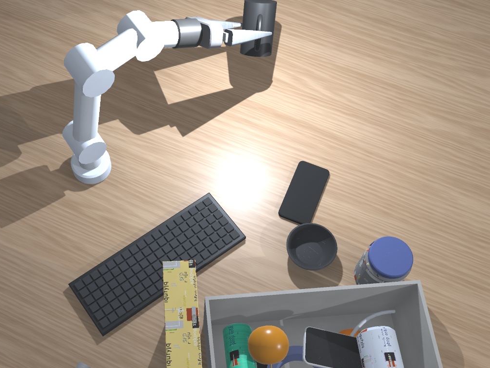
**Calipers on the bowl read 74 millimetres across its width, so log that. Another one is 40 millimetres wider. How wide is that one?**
It works out to 114 millimetres.

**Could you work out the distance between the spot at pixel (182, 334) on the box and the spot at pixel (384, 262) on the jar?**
Straight line: 330 millimetres.

